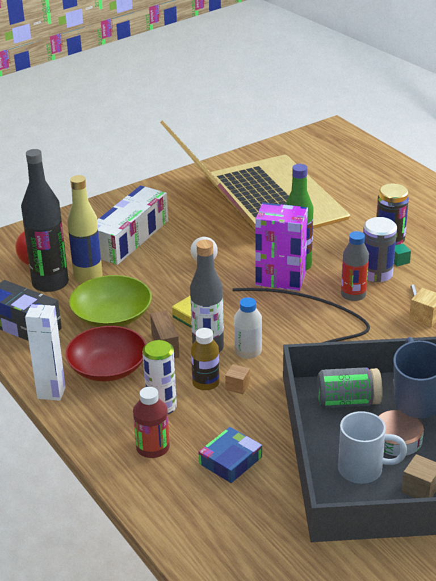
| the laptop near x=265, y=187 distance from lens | 2.58 metres |
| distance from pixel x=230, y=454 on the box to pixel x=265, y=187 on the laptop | 0.91 metres |
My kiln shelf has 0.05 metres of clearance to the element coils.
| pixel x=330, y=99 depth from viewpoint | 4.77 metres |
